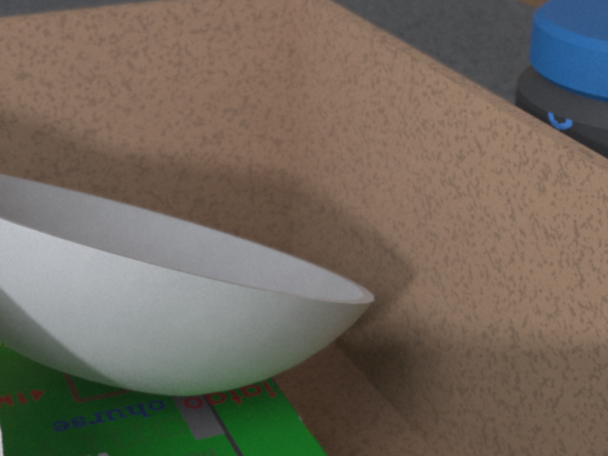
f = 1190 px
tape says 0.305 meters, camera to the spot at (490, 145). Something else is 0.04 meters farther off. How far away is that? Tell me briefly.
That would be 0.345 meters.
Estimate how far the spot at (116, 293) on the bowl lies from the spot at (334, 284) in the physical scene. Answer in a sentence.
As the crow flies, the spot at (116, 293) on the bowl to the spot at (334, 284) is 0.099 meters.
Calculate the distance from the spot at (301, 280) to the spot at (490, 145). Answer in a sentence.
The spot at (301, 280) and the spot at (490, 145) are 0.079 meters apart.
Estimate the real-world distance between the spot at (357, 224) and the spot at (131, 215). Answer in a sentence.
Taking depth into account, the spot at (357, 224) and the spot at (131, 215) are 0.073 meters apart.
